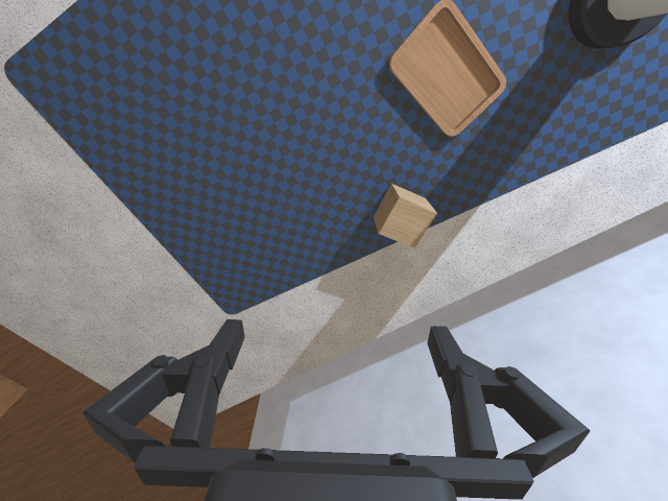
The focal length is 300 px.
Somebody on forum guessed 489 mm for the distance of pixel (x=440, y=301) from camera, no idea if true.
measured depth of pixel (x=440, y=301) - 473 mm
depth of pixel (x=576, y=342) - 530 mm
